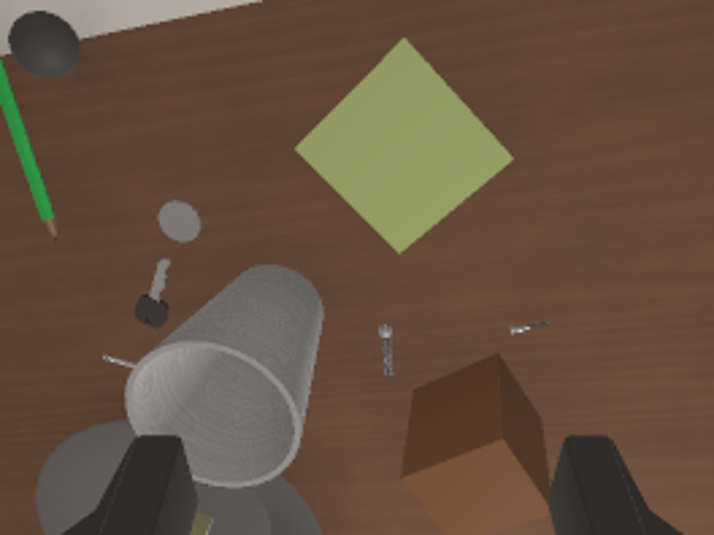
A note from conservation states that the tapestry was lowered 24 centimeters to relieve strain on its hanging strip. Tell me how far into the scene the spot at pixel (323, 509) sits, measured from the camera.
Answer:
roughly 43.6 centimeters
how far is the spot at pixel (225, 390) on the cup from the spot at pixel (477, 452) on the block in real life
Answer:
roughly 13.8 centimeters
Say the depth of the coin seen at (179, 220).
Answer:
roughly 35.2 centimeters
